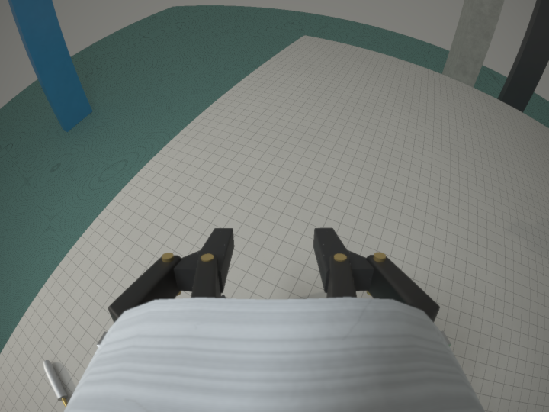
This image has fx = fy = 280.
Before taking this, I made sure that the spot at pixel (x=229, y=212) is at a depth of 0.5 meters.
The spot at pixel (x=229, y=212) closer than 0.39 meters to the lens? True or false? False.
